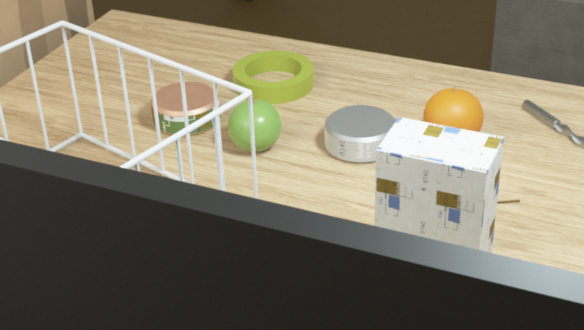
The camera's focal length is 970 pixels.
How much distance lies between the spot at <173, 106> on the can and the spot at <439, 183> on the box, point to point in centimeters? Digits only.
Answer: 44.3
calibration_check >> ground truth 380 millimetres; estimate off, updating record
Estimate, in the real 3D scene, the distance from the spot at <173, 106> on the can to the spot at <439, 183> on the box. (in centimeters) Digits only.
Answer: 38
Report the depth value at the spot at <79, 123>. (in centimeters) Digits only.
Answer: 101.1
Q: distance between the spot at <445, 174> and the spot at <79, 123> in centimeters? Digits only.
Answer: 45.2
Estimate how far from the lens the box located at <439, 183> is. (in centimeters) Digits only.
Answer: 72
